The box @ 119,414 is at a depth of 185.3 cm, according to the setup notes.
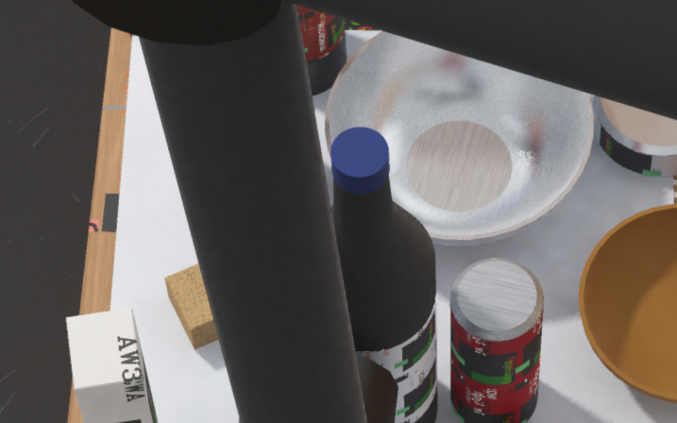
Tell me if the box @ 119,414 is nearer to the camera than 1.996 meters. yes
